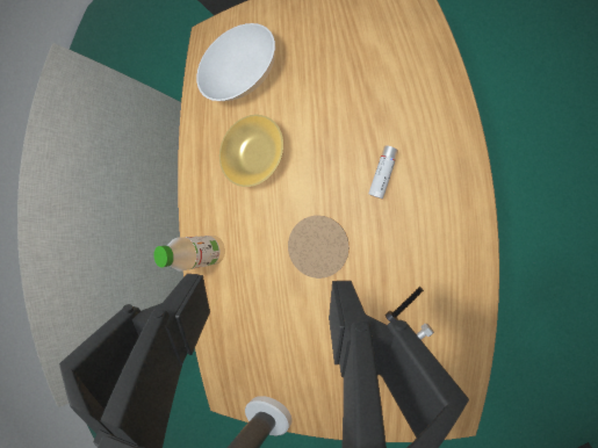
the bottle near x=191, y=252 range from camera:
362 millimeters
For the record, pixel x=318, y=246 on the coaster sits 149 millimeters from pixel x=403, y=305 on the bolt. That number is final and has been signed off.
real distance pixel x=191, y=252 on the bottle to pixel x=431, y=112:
408 millimeters
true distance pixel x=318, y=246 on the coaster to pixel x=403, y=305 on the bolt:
149 millimeters
